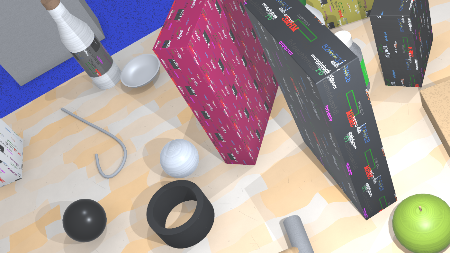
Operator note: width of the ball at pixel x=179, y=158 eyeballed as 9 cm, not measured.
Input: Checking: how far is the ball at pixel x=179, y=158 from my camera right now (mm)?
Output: 987 millimetres
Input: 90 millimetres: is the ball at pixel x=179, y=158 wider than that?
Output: No
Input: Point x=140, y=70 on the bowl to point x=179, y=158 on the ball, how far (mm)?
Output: 318 millimetres
